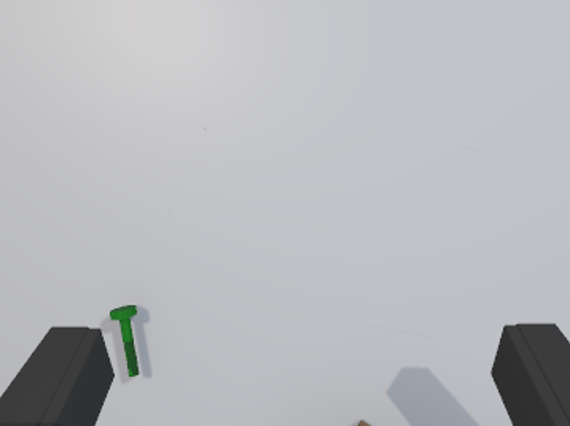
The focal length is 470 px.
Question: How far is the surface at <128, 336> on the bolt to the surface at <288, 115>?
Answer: 0.103 m

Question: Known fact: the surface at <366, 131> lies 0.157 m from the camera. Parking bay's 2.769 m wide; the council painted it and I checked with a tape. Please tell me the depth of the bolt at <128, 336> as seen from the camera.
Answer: 0.182 m

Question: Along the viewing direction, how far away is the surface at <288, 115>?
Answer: 0.163 m

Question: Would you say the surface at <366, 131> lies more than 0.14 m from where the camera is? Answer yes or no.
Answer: yes

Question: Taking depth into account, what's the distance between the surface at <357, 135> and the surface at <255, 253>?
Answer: 0.056 m

